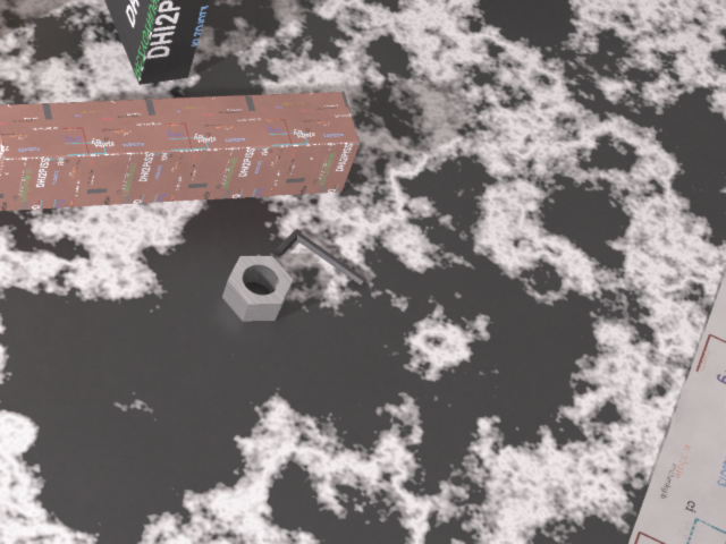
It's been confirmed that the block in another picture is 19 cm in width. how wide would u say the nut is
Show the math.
Depth ≈ 122.4 cm
Edge pixels: (231, 276), (284, 301)
Apparent span = sqrt((284 - 231)^2 + (301 - 276)^2) = 59 px
Focal length ≈ 2230 px
Physical span = depth * apparent span / focal length = 122.4 * 59 / 2230 = 3.2 cm
